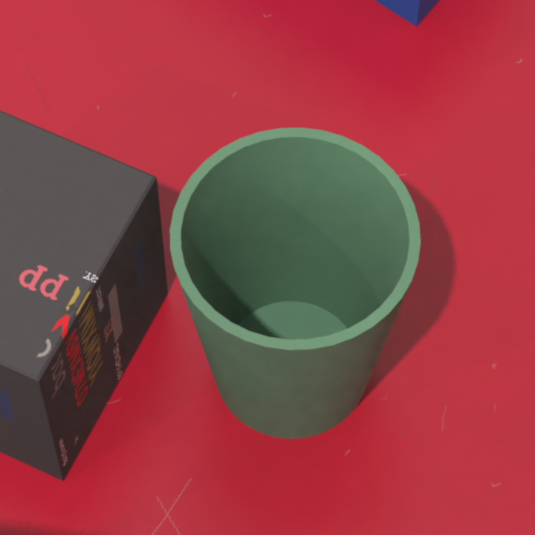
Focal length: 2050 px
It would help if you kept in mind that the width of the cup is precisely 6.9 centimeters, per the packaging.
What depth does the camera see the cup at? 65.9 centimeters from the camera.
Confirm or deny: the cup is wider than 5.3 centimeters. Yes.
